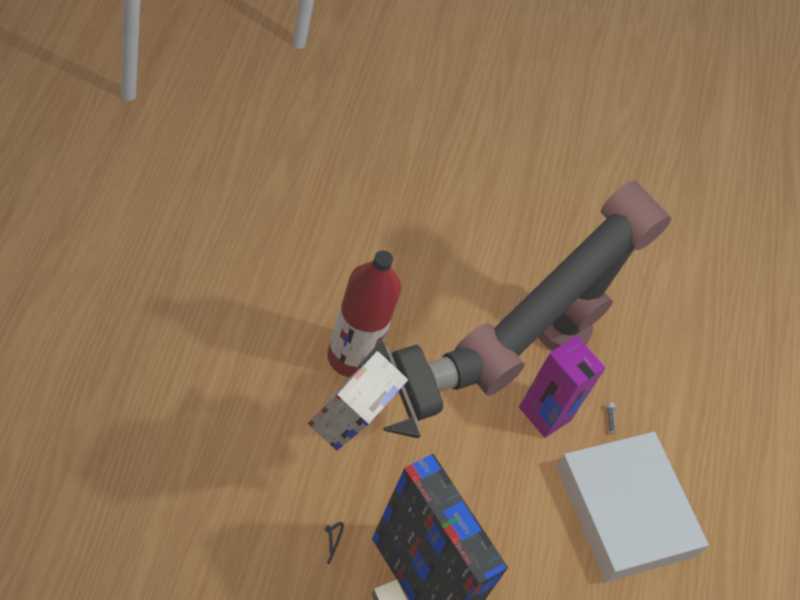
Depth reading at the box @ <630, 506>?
About 7.4 ft.
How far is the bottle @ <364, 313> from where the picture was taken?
About 7.1 ft.
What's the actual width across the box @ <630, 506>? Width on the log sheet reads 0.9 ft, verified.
0.9 ft.
